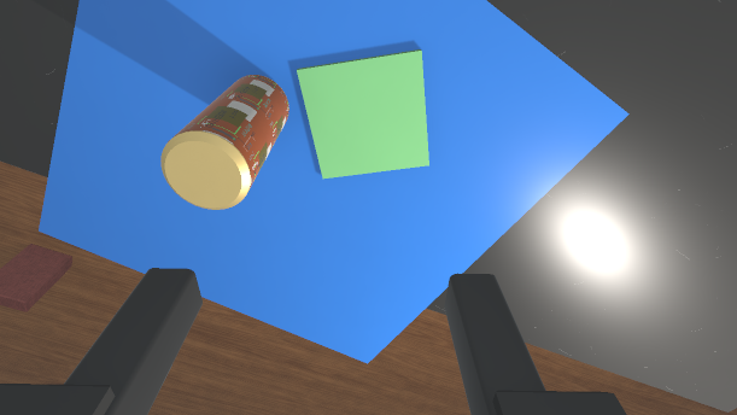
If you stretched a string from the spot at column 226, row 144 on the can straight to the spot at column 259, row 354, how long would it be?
190 cm
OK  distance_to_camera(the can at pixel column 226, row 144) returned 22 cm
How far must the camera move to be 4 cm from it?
18 cm
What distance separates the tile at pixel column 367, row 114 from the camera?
34 cm
